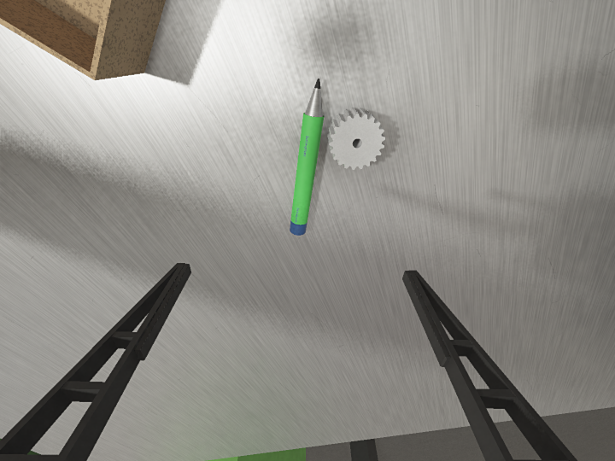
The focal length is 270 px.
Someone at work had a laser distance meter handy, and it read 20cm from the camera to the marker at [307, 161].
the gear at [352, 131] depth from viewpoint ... 18cm.
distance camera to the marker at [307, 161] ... 20cm.
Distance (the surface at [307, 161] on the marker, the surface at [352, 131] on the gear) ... 4cm.
